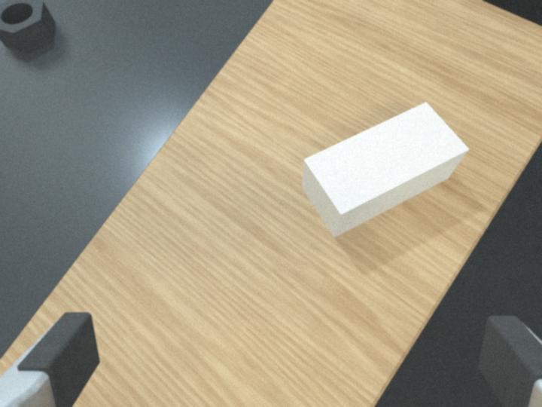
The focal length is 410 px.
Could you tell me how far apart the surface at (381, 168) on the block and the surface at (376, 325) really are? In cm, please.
Around 8.8 cm.

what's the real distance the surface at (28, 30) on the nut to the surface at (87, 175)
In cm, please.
Around 13.8 cm.

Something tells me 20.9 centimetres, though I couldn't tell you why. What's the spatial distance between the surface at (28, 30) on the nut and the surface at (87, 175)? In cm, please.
Around 13.8 cm.

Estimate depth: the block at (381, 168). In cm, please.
Around 23.1 cm.

